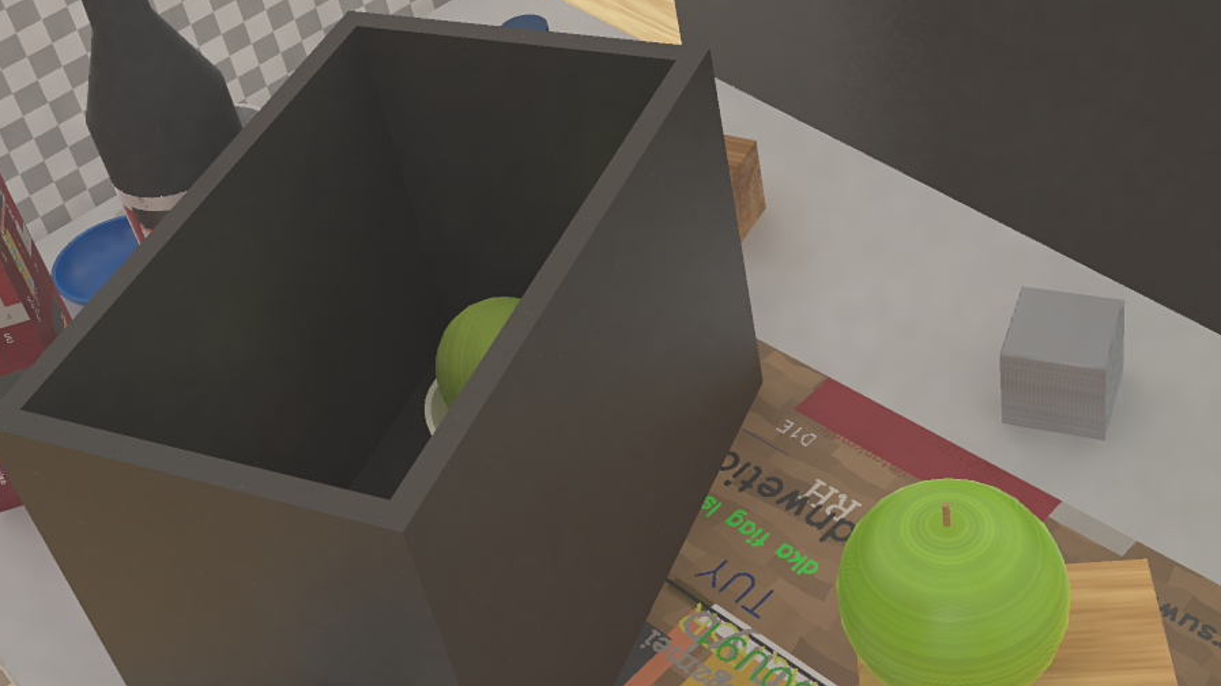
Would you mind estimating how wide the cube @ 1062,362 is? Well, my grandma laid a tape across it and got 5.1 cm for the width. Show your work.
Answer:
Real size = 5.1 cm, as given
No estimate is needed, so the answer is 5.1 cm.
